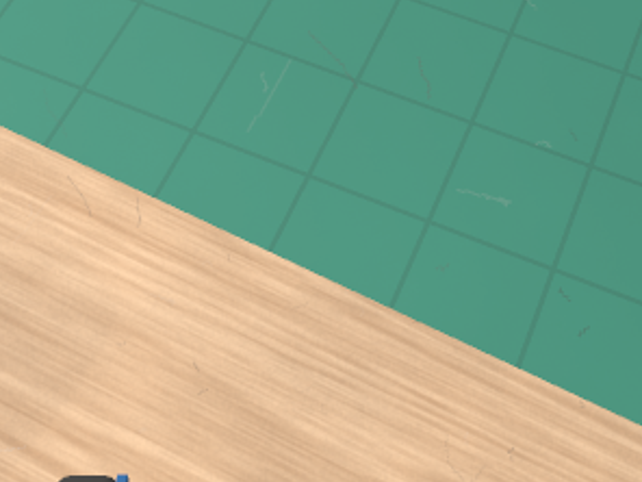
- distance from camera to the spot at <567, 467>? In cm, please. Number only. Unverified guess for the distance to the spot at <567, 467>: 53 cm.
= 23
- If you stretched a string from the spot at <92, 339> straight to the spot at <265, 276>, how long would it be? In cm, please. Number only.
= 3.8
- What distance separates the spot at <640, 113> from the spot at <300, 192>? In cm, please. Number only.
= 8.3
